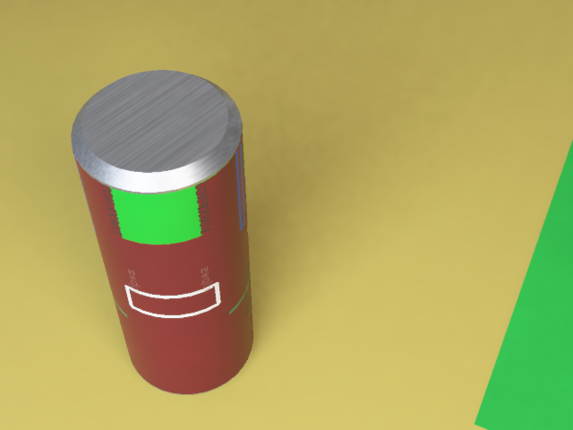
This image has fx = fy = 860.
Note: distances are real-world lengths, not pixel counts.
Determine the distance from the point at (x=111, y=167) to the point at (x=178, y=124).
2.6 centimetres
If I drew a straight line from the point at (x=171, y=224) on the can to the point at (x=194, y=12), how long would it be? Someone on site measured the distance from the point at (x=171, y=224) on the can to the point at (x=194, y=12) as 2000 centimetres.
Roughly 27.9 centimetres. The 2000 centimetres figure must have the wrong number or unit.
